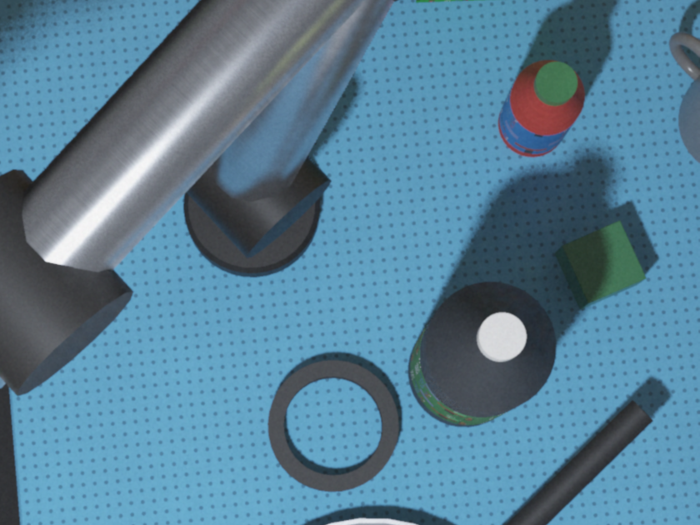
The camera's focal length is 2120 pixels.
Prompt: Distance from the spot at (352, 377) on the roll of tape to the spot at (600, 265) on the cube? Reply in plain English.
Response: I get 21 centimetres.

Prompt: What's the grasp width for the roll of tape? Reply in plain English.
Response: It's about 10 centimetres across.

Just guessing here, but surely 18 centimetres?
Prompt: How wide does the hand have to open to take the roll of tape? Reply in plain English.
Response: Roughly 10 centimetres.

